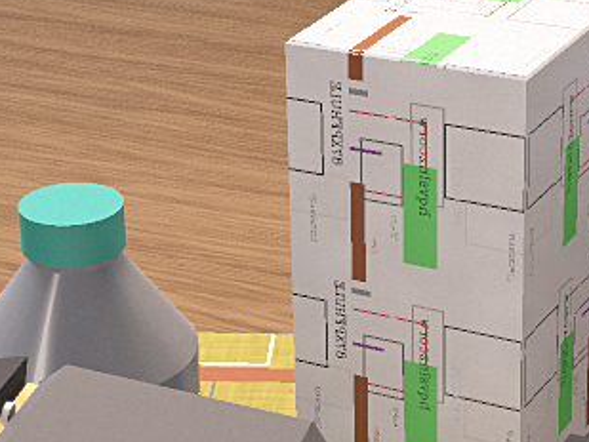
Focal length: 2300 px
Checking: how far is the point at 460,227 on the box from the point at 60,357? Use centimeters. Approx. 11.7 cm
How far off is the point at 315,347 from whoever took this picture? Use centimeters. Approx. 66.5 cm
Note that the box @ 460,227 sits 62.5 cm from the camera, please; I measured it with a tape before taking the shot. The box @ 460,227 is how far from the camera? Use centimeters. 62.5 cm
